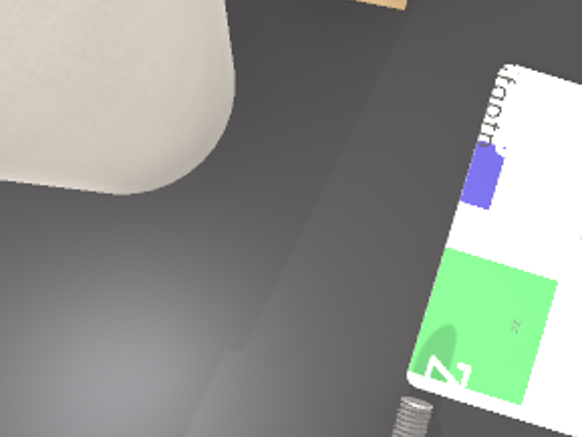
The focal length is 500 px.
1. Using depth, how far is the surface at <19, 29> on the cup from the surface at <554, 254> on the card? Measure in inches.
As the crow flies, the surface at <19, 29> on the cup to the surface at <554, 254> on the card is 4.7 inches.
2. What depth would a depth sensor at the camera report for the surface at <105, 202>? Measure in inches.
Seen from the camera, the surface at <105, 202> lies at a depth of 5.2 inches.
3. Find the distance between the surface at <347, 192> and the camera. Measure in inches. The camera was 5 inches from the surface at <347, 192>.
Along the camera's viewing axis, the surface at <347, 192> is 5 inches out.
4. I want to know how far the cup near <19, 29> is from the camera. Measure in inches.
The distance from the camera to the cup near <19, 29> is 1.8 inches.
